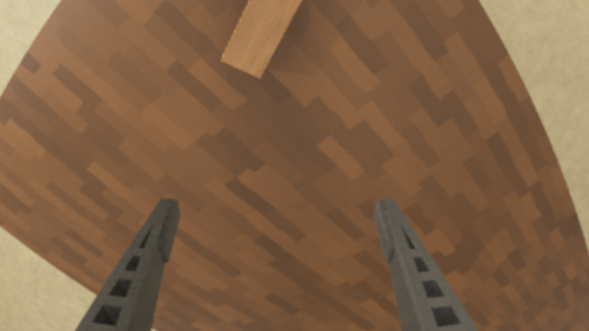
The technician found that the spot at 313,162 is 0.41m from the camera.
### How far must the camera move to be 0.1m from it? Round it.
0.31m

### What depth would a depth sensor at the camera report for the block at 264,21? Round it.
Approx. 0.3m

